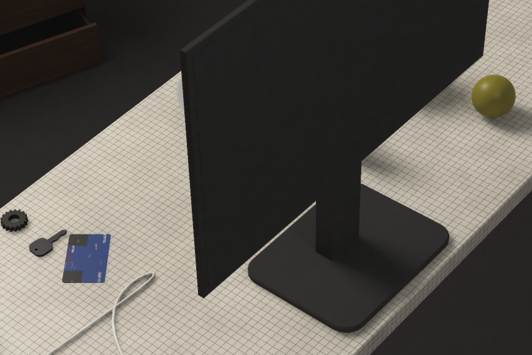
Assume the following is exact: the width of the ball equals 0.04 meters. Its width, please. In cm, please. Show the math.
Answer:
Physical size = 4.0 cm, as given
There's nothing to calculate: the width is 4.0 cm.
